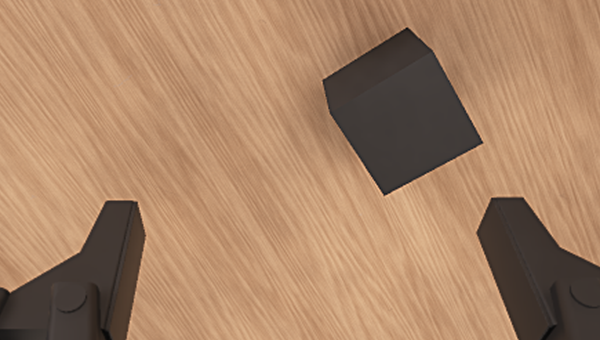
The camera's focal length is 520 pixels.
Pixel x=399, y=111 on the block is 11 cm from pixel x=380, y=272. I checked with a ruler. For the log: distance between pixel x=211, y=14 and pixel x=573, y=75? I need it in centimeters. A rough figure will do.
Straight line: 15 cm.
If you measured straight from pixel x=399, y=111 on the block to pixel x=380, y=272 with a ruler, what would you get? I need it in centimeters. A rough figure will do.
The stated value is 11 cm.
